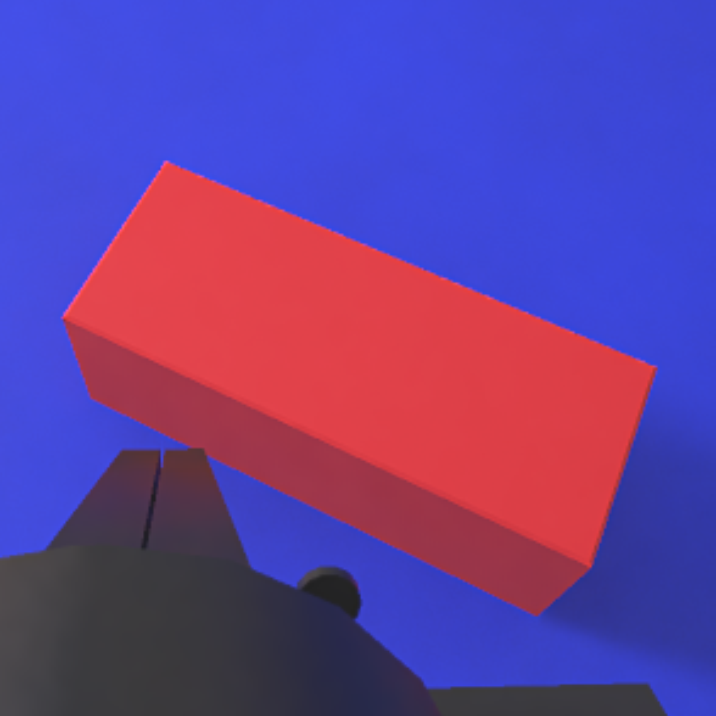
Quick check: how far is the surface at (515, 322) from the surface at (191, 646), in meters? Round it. 0.15 meters.
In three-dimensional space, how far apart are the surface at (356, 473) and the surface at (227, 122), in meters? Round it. 0.11 meters.
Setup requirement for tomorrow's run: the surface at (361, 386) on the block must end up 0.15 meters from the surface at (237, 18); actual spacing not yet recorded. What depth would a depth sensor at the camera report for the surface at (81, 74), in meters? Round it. 0.27 meters.
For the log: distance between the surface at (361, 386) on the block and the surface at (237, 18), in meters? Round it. 0.14 meters.
